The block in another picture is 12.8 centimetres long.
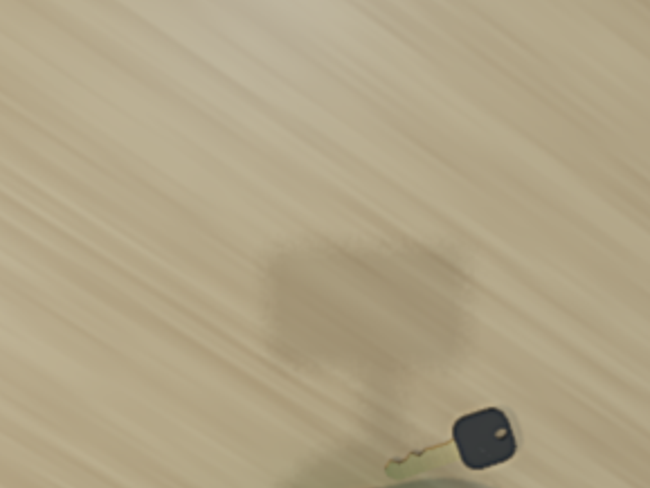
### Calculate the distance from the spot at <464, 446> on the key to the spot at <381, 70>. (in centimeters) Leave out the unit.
12.9

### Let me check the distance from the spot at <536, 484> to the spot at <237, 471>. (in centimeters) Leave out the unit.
10.6

